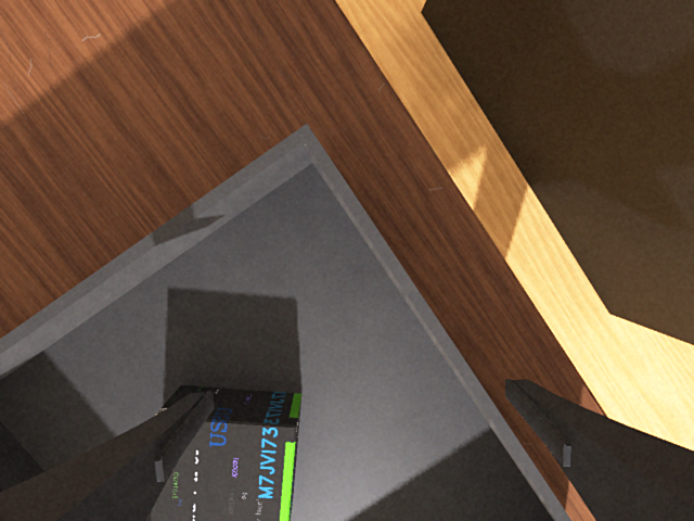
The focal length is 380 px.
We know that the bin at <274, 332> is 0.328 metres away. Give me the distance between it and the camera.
0.328 metres.
